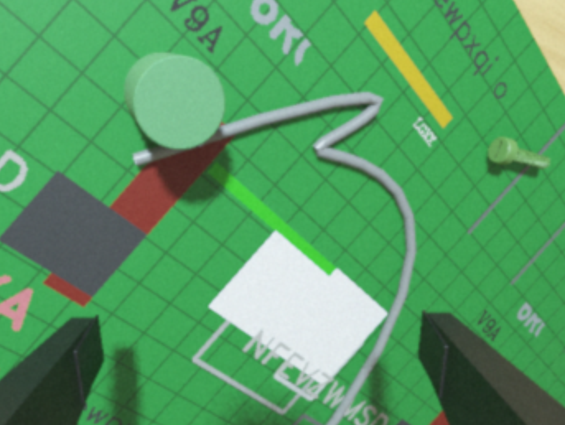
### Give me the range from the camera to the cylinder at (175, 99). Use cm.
approx. 13.2 cm

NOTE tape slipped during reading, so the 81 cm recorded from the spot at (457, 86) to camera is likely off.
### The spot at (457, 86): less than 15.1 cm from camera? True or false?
false

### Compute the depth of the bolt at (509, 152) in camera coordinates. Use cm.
approx. 21 cm

